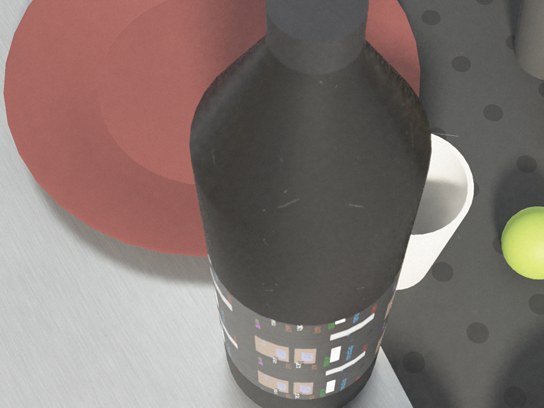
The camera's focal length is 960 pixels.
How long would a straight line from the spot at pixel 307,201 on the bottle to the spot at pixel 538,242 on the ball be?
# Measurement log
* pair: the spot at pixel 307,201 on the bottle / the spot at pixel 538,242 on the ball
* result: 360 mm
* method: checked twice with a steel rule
360 mm
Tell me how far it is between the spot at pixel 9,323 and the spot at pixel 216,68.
289 mm
